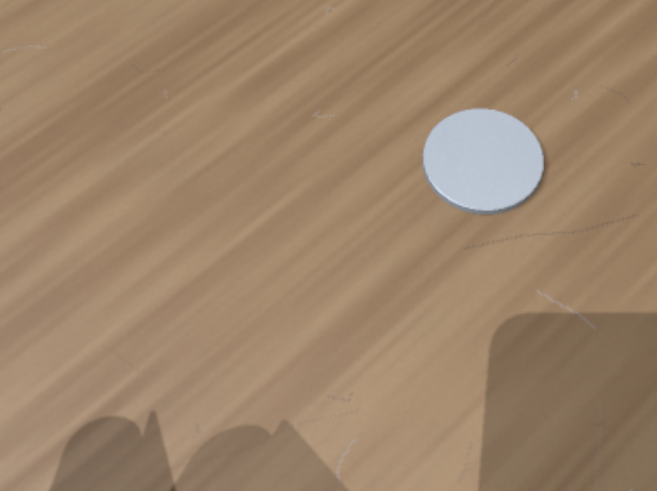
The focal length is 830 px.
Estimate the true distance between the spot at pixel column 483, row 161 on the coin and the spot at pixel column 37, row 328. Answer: approx 86 mm
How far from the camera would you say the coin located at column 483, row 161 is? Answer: I'd say 154 mm.
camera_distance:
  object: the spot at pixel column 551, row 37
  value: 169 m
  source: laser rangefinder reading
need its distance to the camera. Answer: That 169 m doesn't fit this picture. I'd estimate 169 mm.
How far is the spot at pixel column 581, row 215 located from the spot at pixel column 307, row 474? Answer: Close to 68 mm.
